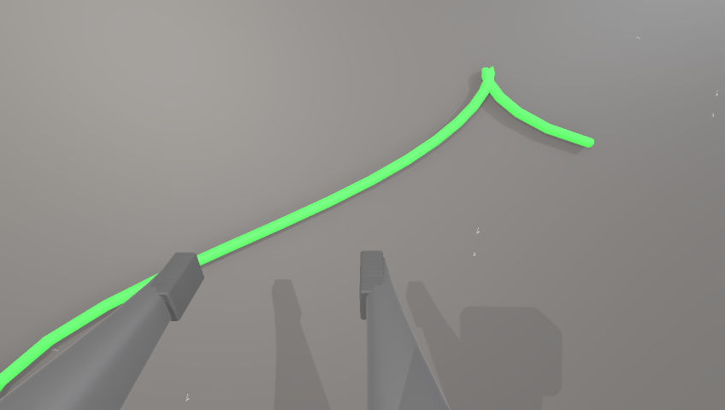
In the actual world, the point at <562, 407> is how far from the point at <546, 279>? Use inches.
3 inches
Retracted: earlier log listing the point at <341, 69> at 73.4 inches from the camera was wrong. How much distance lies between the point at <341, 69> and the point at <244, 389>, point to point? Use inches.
6.4 inches
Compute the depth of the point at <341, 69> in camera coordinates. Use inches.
6.4 inches
